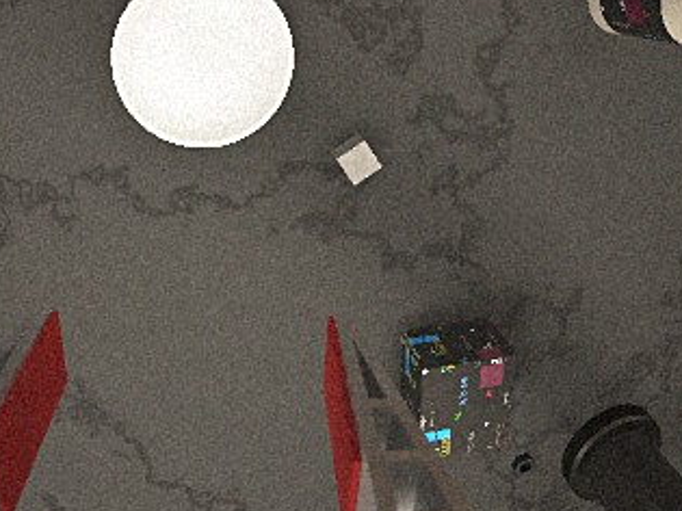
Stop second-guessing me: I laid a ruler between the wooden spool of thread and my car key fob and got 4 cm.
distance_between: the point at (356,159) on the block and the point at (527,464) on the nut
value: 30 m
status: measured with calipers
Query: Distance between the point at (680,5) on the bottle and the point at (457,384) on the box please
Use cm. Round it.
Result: Approximately 26 cm
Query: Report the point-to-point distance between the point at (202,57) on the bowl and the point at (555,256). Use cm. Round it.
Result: Approximately 27 cm
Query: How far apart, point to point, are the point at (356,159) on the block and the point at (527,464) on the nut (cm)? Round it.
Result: It looks closer to 30 cm, so I'd double-check that 30 m.
